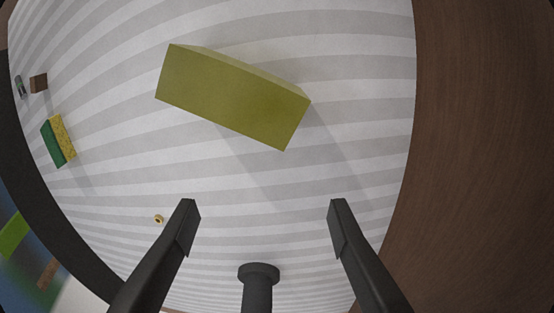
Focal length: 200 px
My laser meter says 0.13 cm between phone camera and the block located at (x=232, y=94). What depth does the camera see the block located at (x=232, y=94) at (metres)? About 0.132 meters, going by the photo. Is 0.13 cm a typo?
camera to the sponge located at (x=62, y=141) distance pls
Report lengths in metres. 0.196 meters
